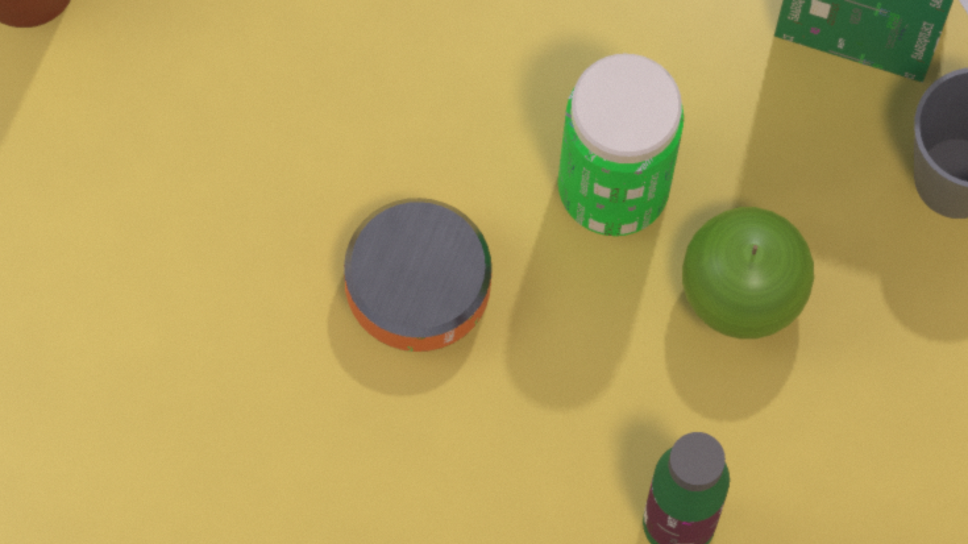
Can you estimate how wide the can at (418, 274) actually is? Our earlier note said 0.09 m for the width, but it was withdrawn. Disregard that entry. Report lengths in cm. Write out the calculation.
Depth ≈ 205.7 cm
Edges: (345, 274), (490, 274)
Span in pixels = 490 − 345 = 145 px
Focal length ≈ 3580 px
Actual span = depth × span in pixels / focal length = 205.7 × 145 / 3580 = 8.3 cm
